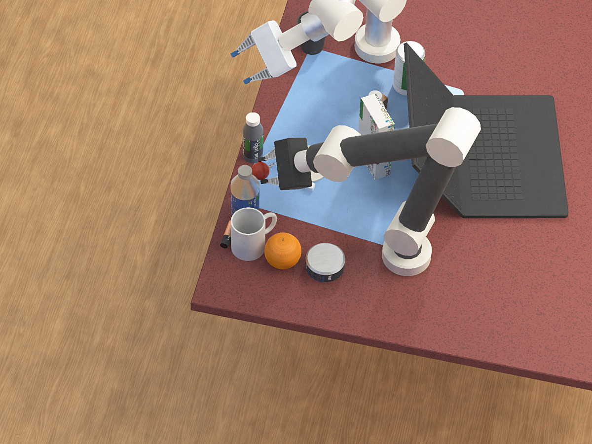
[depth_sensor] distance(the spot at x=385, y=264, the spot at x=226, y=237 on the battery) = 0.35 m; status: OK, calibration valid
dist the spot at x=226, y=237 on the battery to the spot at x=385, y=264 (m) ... 0.35
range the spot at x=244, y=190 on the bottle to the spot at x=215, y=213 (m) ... 0.9
